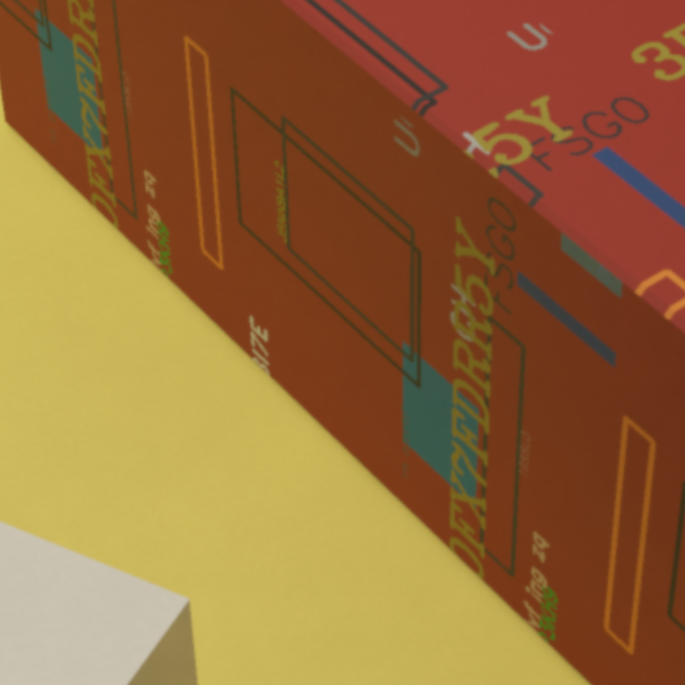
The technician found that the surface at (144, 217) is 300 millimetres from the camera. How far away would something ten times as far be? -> 3000 millimetres
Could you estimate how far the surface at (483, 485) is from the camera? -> ~258 millimetres
